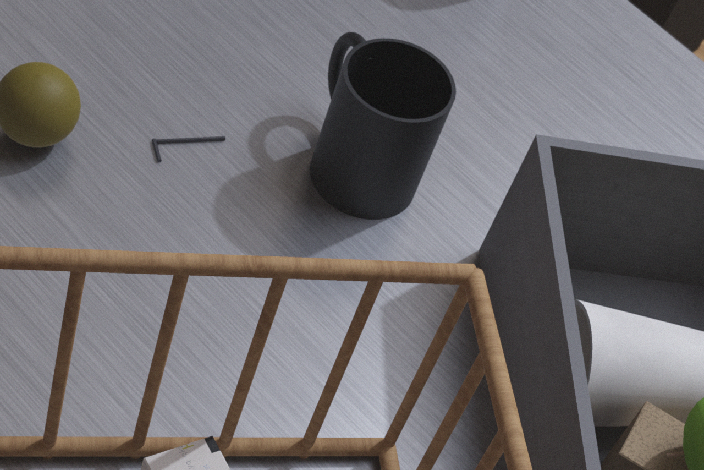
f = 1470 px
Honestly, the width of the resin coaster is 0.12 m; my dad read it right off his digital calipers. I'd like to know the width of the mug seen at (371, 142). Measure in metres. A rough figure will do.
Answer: Just about 0.08 m.
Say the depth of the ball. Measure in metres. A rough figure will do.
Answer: I'd estimate 0.95 m.
